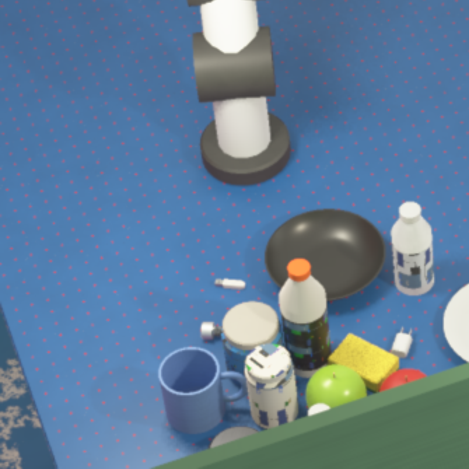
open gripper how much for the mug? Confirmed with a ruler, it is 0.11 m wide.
0.11 m

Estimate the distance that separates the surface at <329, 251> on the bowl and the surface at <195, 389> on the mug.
0.31 m

